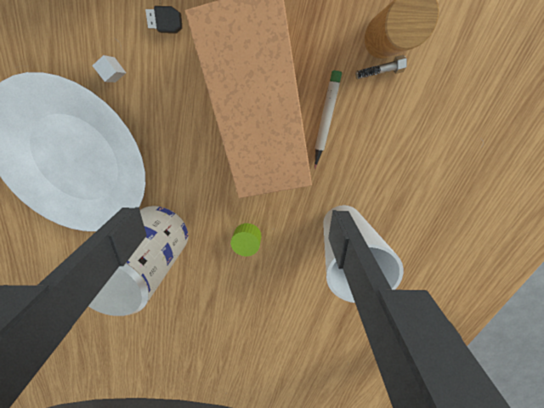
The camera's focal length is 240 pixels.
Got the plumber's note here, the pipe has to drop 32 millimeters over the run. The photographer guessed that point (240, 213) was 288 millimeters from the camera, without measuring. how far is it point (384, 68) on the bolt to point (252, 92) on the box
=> approx 131 millimeters
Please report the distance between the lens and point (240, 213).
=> 309 millimeters, roughly.
